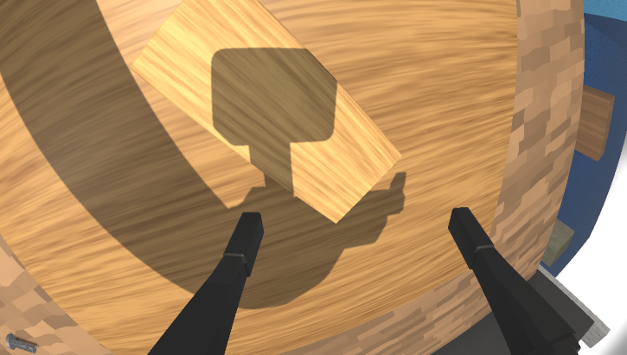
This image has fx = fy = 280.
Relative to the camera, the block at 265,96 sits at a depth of 9 centimetres.
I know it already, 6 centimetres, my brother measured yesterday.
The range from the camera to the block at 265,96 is 6 centimetres.
